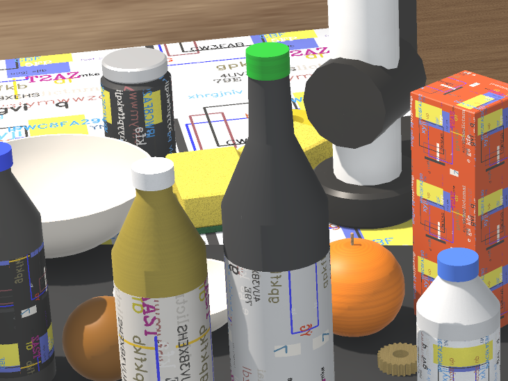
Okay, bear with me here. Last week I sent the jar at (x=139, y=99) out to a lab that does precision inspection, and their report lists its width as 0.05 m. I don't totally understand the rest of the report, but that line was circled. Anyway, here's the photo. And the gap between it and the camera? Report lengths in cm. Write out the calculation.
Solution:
Actual span = 5.0 cm, as given
Endpoints: (102, 105), (172, 100)
Span in the image = √((172 - 102)² + (105 - 100)²) = 70 px
Focal length ≈ 1940 px
Depth = focal length · actual span / span in the image = 1940 · 5.0 / 70 = 138.6 cm
